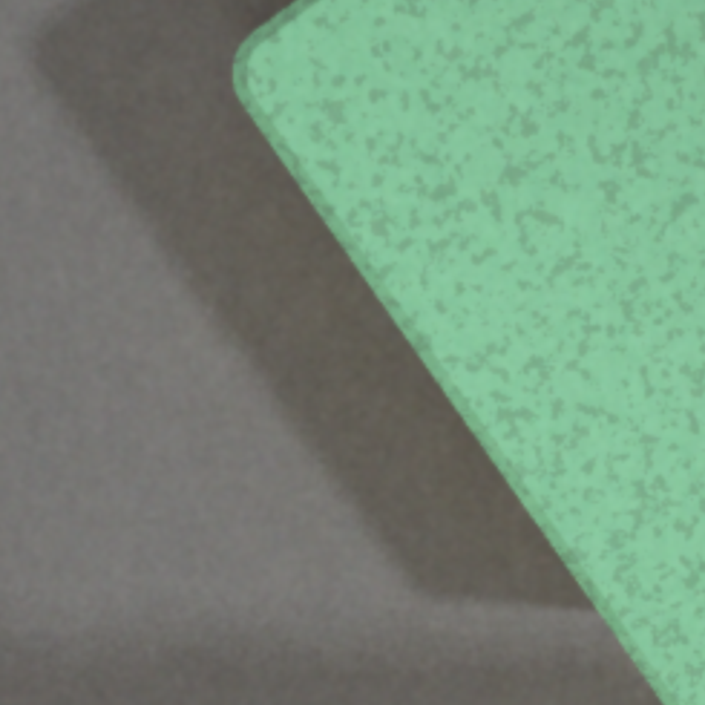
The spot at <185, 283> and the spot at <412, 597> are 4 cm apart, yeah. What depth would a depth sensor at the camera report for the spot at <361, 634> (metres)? 0.138 m
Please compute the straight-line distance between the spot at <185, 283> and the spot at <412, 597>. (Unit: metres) 0.04 m
